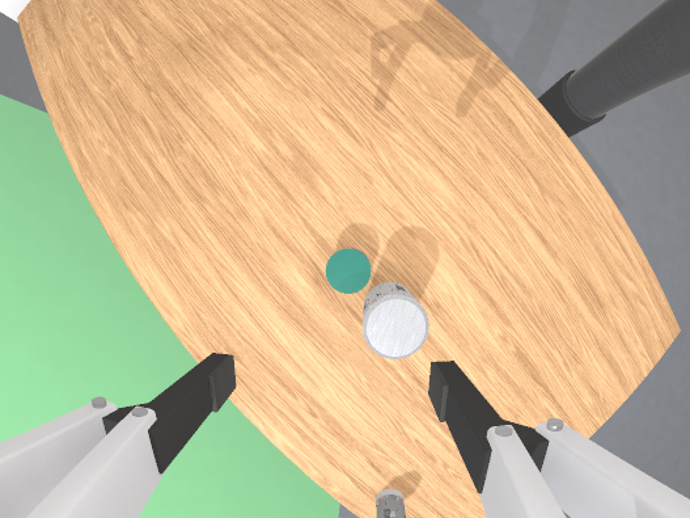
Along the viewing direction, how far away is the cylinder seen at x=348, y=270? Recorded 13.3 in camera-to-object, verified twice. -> 13.3 in
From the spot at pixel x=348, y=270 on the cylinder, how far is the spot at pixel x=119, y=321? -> 20.5 in
